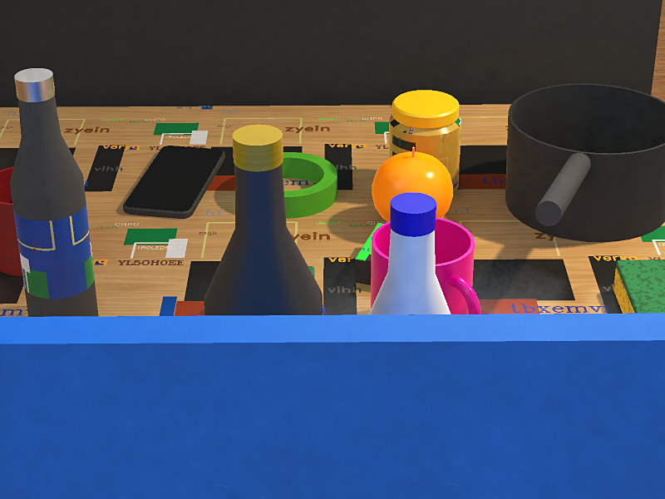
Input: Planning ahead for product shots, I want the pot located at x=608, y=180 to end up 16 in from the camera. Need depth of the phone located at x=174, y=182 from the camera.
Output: 54.9 in.
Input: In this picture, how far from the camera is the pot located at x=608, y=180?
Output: 49.6 in.
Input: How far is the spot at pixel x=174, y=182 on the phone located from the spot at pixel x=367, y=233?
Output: 8.7 in.
